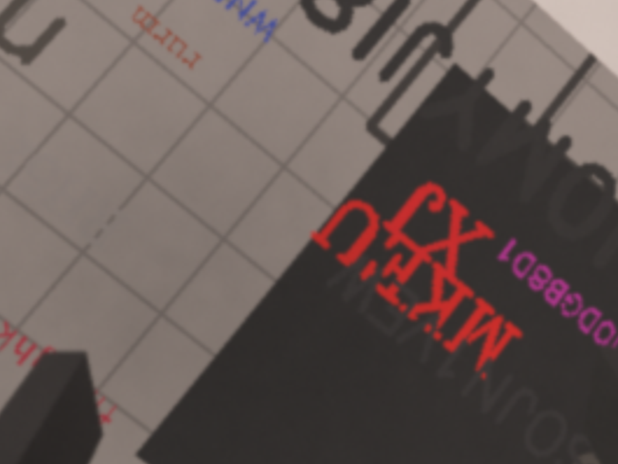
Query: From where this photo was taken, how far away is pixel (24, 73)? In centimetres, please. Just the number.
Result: 21.3
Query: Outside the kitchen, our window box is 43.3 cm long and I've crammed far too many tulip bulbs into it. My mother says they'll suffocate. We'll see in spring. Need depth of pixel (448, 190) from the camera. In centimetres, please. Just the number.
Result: 22.1
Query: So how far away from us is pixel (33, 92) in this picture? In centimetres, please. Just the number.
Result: 21.3
